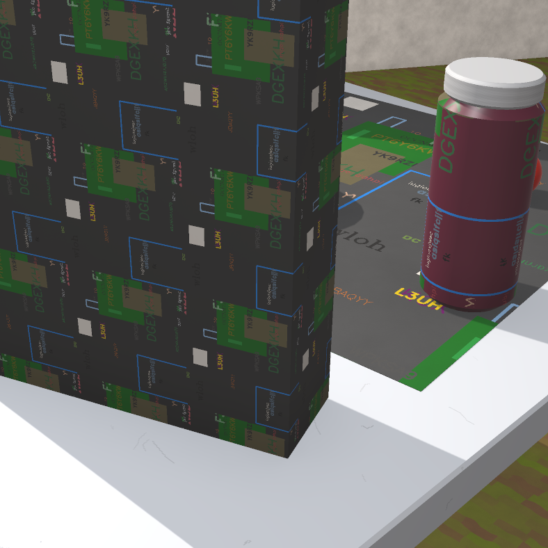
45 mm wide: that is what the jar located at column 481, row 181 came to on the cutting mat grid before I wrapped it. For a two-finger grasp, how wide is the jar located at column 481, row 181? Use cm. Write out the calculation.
Real size ≈ 4.5 cm, as given
There's nothing to calculate: the width is 4.5 cm.
